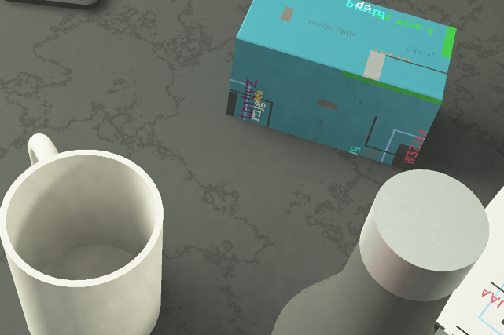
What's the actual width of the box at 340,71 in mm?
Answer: ~123mm.
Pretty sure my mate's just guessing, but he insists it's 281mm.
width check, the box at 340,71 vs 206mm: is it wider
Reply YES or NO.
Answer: NO.
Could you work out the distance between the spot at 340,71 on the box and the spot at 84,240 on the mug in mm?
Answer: ~171mm.
